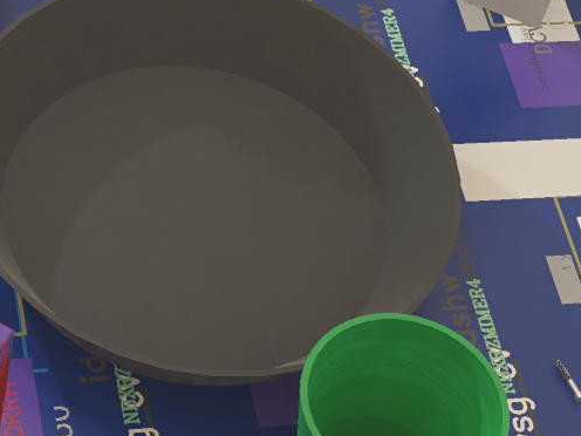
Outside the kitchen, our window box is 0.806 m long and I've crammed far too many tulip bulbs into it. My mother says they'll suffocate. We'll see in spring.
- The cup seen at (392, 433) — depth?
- 0.889 m.
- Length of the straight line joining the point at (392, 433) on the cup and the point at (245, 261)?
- 0.114 m.
